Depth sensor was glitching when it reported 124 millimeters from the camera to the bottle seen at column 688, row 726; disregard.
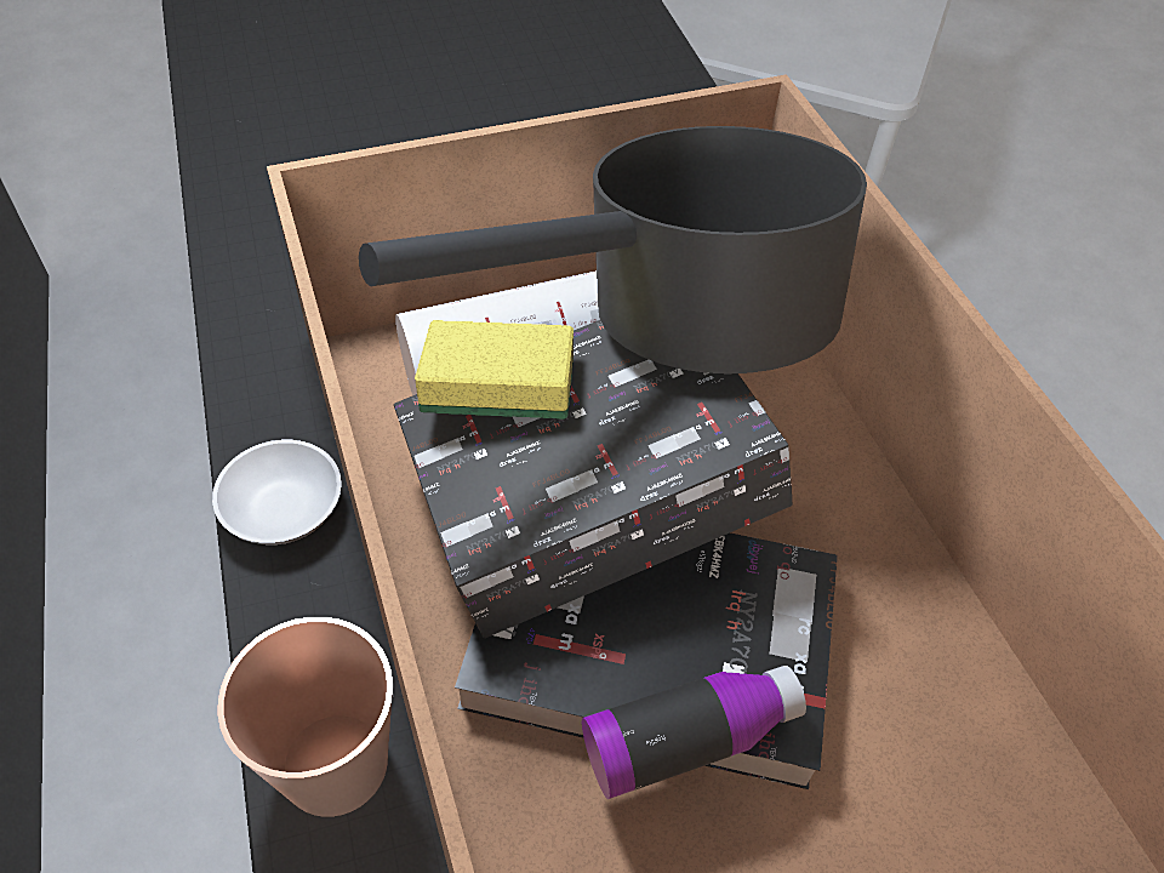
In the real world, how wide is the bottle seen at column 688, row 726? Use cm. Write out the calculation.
Depth ≈ 58.1 cm
Endpoints: (682, 684), (708, 762)
Apparent size = sqrt((708 - 682)^2 + (762 - 684)^2) = 82 px
Focal length ≈ 1040 px
True size = depth * apparent size / focal length = 58.1 * 82 / 1040 = 4.6 cm
